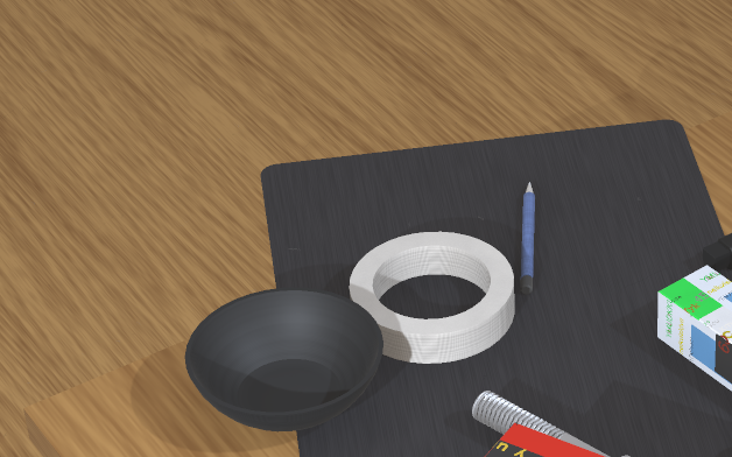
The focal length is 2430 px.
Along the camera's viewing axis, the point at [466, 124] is 336 cm out.
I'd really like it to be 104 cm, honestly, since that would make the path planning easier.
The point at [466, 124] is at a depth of 336 cm.
